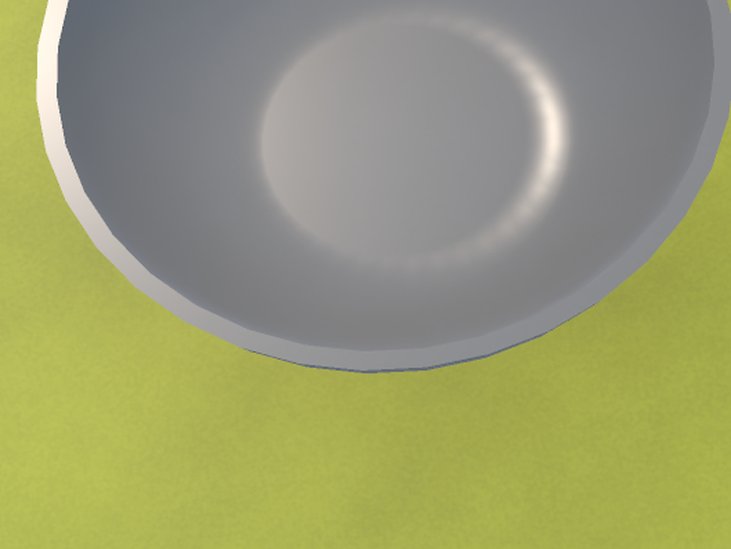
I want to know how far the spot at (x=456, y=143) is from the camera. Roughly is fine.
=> 54 centimetres.
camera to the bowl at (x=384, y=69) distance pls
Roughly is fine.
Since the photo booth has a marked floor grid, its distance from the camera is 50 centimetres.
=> 50 centimetres.
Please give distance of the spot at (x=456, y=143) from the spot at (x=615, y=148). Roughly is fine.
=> 2 centimetres.
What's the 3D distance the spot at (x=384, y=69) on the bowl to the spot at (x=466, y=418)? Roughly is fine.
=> 5 centimetres.
